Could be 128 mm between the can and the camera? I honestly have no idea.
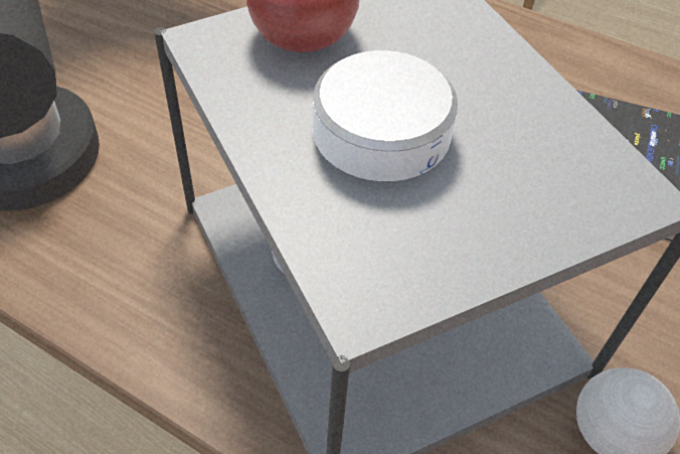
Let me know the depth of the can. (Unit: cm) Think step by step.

Real size: about 8.2 cm
Endpoints: (313, 116), (456, 116)
Apparent size = 456 - 313 = 143 px
Focal length: about 750 px
Depth = focal length * real size / apparent size = 750 * 8.2 / 143 = 43.0 cm
